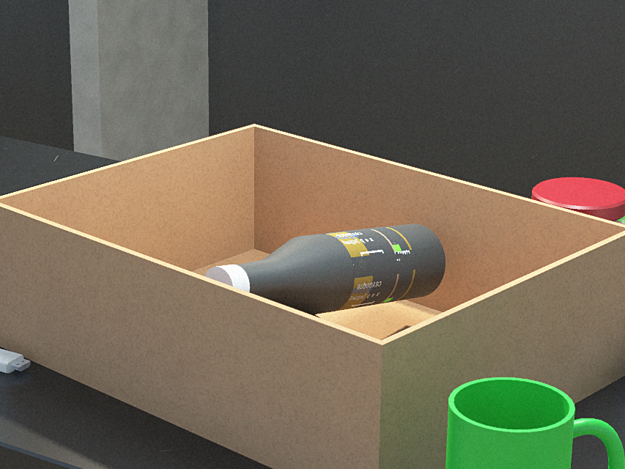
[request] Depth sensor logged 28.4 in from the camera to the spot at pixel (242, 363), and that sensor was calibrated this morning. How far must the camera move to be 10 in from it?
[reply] 18.4 in
